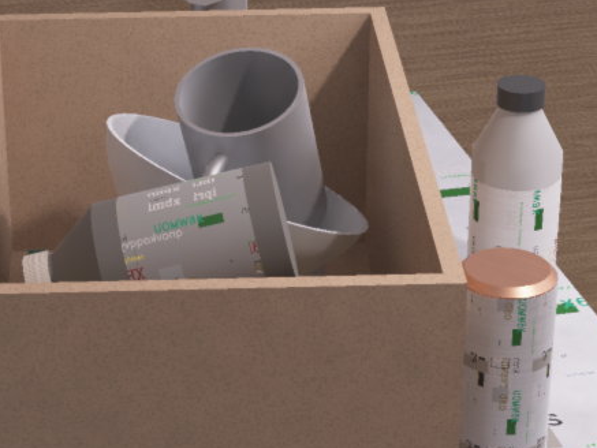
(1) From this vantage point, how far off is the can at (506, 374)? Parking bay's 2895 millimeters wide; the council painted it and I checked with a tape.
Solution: 1039 millimeters
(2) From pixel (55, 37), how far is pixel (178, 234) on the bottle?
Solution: 300 millimeters
